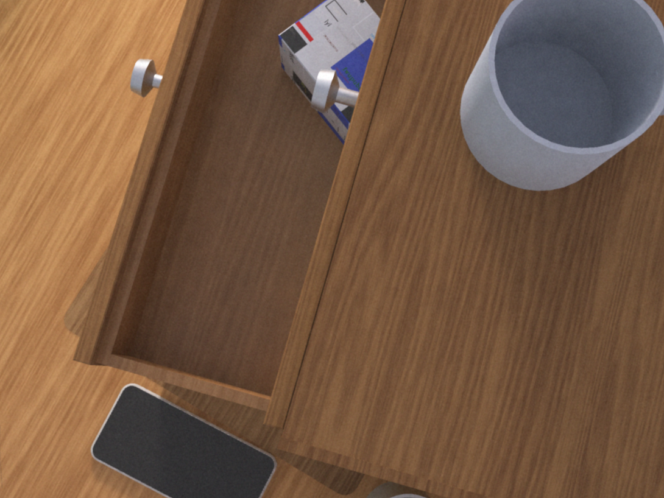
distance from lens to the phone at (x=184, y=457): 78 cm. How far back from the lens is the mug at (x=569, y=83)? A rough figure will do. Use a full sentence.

The camera is separated from the mug at (x=569, y=83) by 49 cm.

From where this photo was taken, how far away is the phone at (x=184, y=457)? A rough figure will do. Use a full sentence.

The camera sees the phone at (x=184, y=457) at a depth of 78 cm.

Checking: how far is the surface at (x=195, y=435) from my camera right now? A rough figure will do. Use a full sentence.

The distance between the lens and the surface at (x=195, y=435) is 78 cm.

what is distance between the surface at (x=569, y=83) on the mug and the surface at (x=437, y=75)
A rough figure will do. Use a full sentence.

Going straight from the surface at (x=569, y=83) on the mug to the surface at (x=437, y=75) covers 7 cm.

